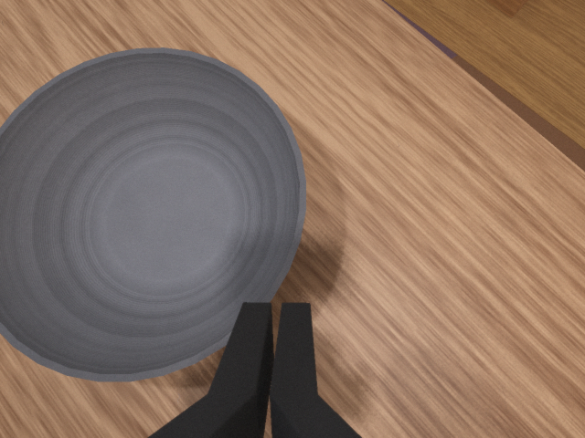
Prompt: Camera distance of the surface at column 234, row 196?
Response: 216 mm

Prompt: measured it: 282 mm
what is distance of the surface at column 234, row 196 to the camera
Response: 282 mm

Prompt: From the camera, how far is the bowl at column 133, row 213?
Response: 288 mm

